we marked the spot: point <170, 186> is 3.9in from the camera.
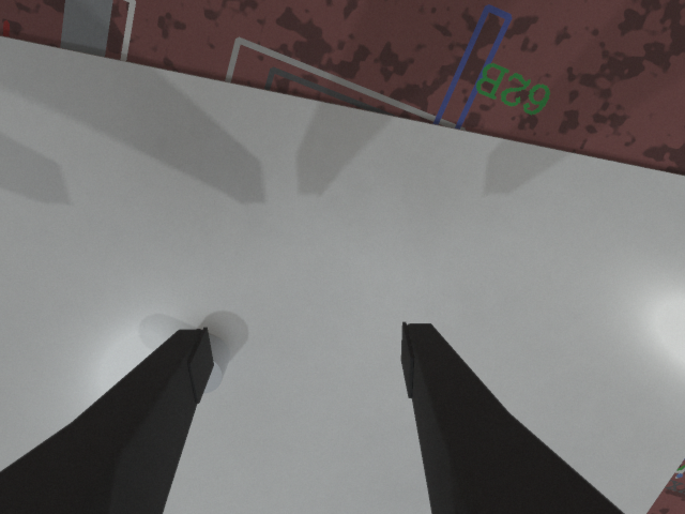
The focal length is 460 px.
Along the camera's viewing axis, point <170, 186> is 3.9in out.
